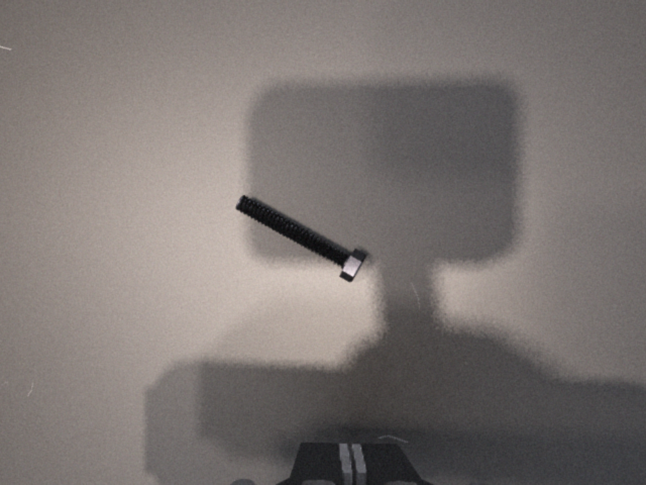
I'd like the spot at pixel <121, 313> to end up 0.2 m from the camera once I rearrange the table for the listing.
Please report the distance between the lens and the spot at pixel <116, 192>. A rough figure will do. ~0.15 m
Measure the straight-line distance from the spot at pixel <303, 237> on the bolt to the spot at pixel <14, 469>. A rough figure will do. ~0.12 m
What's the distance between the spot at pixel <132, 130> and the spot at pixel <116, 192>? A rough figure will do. ~0.02 m
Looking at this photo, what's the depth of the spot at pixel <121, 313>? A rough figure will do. ~0.15 m
